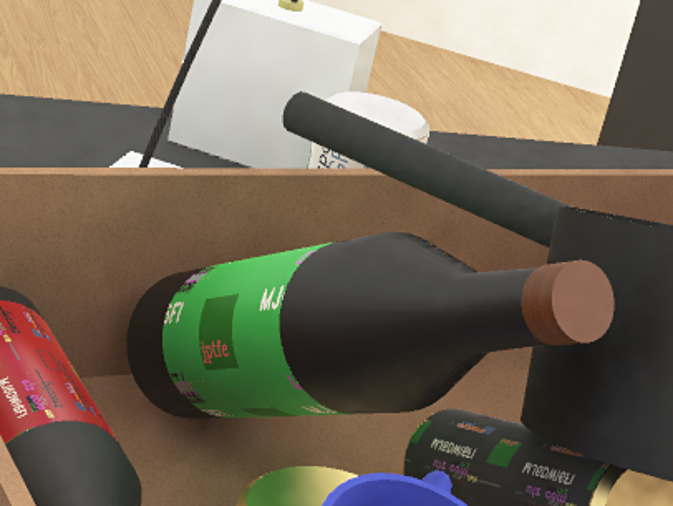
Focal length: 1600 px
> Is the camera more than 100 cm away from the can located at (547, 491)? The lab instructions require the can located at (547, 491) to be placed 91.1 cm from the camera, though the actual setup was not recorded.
no
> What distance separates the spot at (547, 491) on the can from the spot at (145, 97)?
around 247.9 cm
